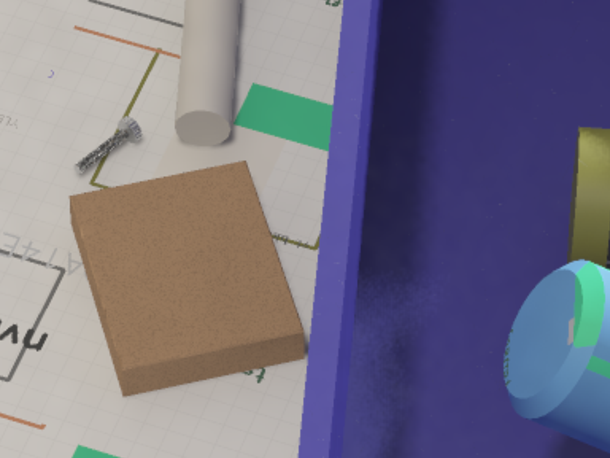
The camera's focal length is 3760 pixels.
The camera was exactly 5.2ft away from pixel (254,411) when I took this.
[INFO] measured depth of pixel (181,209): 5.3ft
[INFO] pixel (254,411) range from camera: 5.2ft
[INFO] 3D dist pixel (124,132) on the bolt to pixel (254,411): 0.5ft
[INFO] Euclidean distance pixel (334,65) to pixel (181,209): 0.4ft
